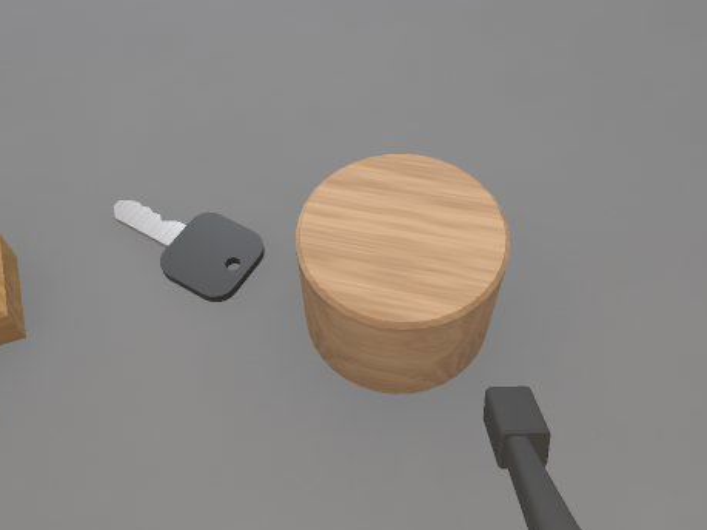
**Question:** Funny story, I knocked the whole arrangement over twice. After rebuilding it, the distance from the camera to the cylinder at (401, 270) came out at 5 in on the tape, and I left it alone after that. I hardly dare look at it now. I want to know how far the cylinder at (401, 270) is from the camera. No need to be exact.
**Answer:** 5 in.

